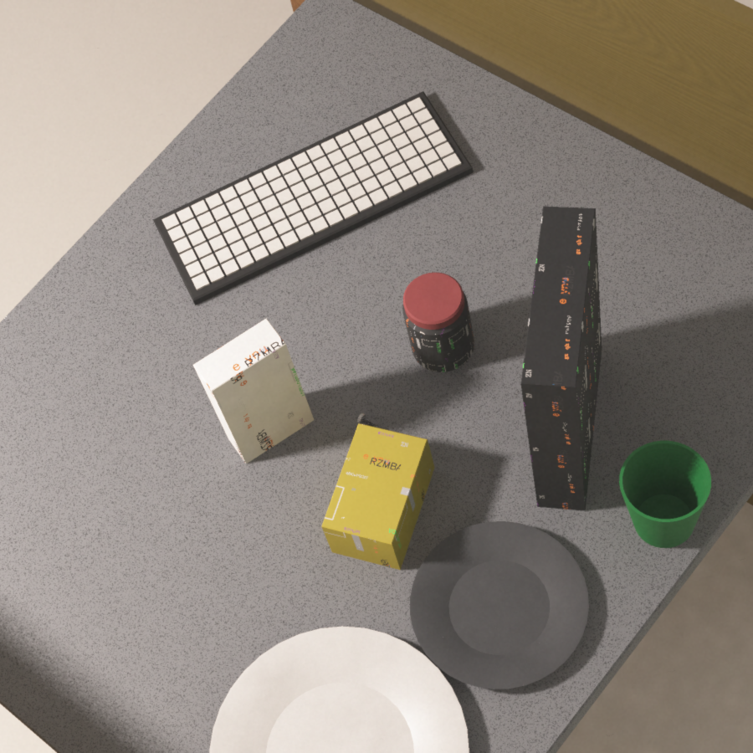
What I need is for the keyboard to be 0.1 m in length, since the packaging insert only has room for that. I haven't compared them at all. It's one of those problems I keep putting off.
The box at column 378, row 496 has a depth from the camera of 1.7 m.
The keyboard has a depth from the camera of 2 m.
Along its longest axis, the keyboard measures 0.4 m.
